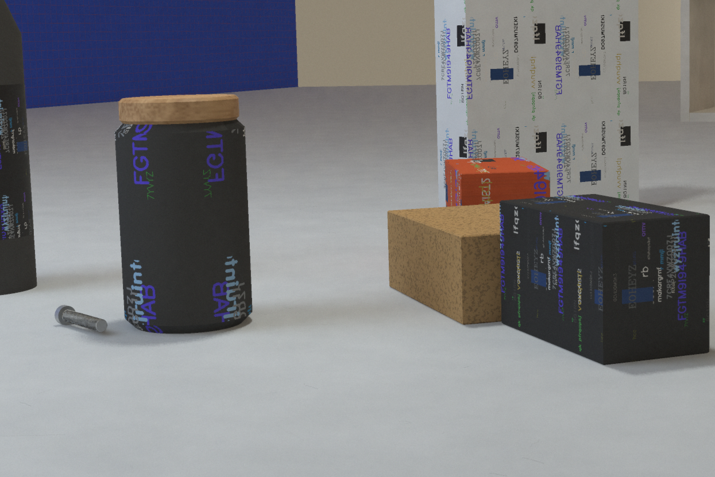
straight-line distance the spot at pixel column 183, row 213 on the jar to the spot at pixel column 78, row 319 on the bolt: 10 centimeters
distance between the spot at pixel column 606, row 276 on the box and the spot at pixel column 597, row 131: 63 centimeters
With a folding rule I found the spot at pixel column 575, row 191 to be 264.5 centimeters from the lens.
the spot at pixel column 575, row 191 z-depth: 264.5 centimeters
